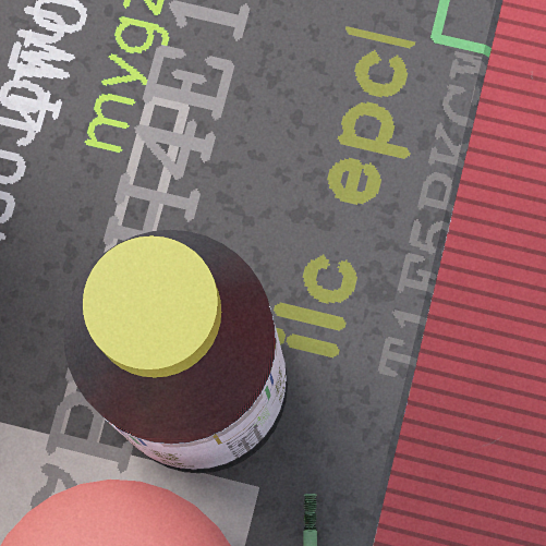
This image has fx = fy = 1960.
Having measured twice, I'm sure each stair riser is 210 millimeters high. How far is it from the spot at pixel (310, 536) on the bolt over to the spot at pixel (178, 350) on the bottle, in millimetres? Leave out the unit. 140
